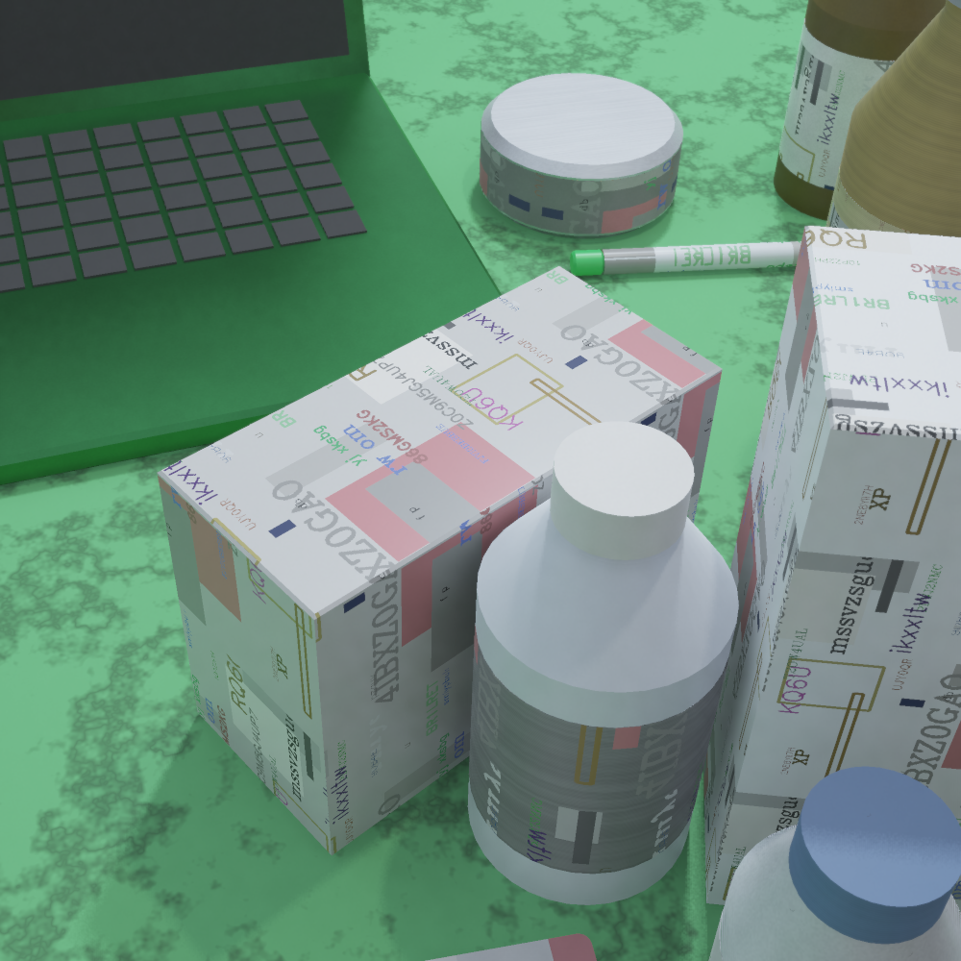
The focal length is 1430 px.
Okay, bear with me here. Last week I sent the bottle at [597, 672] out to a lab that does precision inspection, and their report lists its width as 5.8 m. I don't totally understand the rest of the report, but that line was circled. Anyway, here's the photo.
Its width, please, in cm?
About 5.8 cm, going by the photo. Is 5.8 m a typo?

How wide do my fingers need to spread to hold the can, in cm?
8.2 cm

